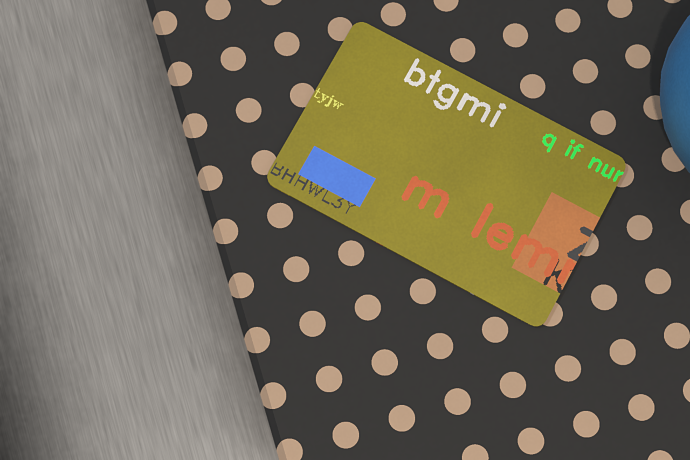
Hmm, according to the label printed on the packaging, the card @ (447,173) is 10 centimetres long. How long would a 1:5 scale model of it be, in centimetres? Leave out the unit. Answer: 2
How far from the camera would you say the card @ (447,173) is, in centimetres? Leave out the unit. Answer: 50.3
